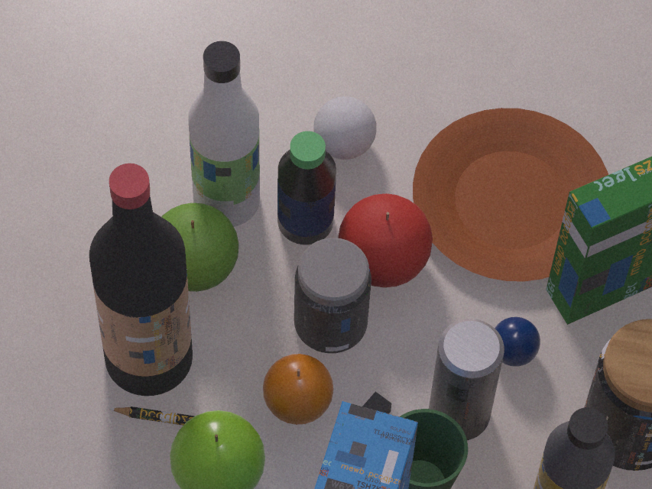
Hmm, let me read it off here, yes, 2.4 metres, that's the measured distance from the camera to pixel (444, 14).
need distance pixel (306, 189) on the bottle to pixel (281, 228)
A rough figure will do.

Taking depth into account, pixel (306, 189) on the bottle and pixel (281, 228) are 0.1 metres apart.

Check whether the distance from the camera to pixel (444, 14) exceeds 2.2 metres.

yes

